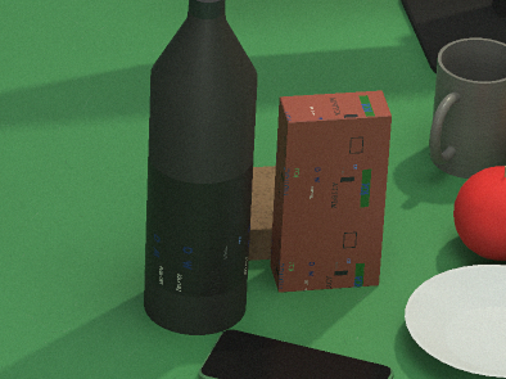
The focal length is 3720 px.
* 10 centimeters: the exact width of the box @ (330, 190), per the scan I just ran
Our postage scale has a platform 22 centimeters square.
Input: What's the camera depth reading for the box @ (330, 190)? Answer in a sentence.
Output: Seen from the camera, the box @ (330, 190) lies at a depth of 331 centimeters.
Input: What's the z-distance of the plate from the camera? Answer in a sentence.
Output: The plate sits 334 centimeters from the camera.
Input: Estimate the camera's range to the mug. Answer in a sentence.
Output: The camera sees the mug at a depth of 348 centimeters.
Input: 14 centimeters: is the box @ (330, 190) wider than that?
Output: nope
